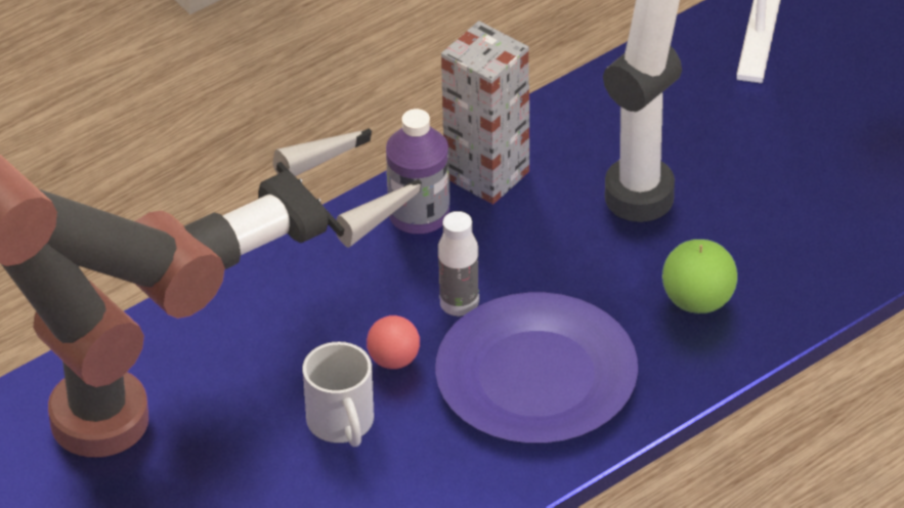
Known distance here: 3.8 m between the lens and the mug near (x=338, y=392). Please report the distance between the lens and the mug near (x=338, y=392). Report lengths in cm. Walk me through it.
Depth ≈ 380.0 cm (as stated)
Answer: 380.0 cm
